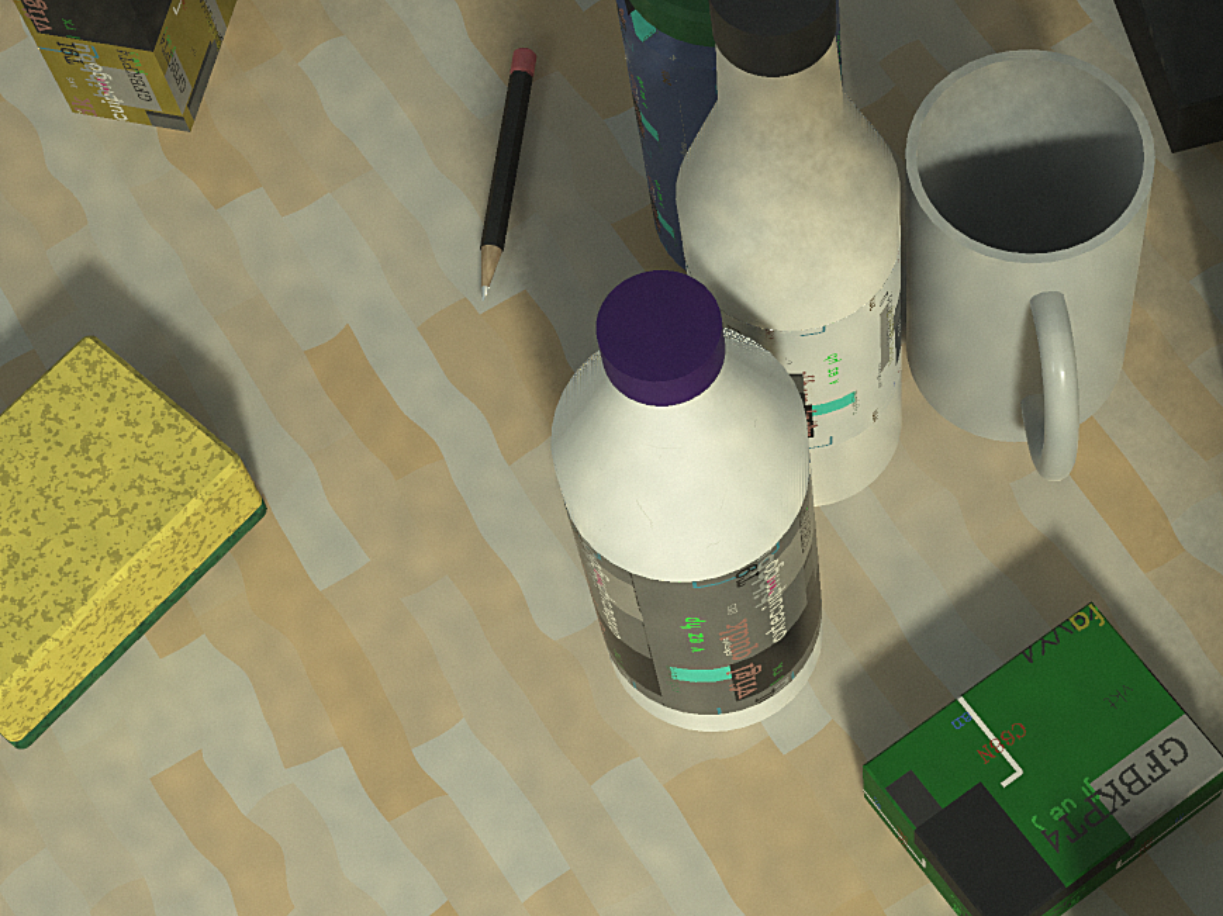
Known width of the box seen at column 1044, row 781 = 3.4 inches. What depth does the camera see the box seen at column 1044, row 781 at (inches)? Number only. 29.1
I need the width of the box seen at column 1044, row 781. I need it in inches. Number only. 3.4
